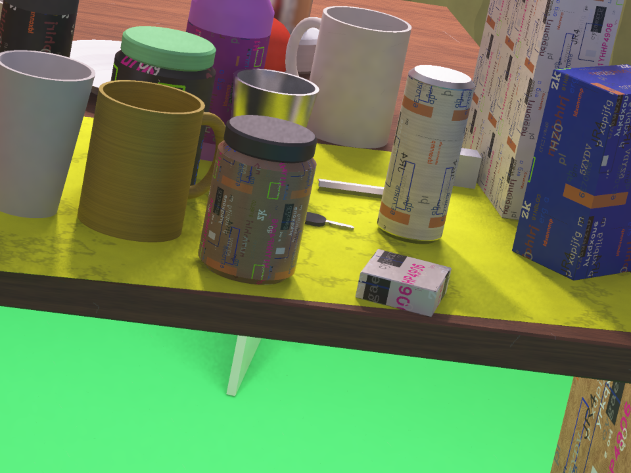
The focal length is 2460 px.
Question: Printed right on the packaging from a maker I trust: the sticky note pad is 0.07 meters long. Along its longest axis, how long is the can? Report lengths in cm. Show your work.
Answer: Depth ≈ 193.6 cm
Endpoints: (407, 242), (444, 68)
Apparent size = √((444 - 407)² + (242 - 68)²) = 178 px
Physical size = depth × apparent size / focal length = 193.6 × 178 / 2460 = 14.0 cm
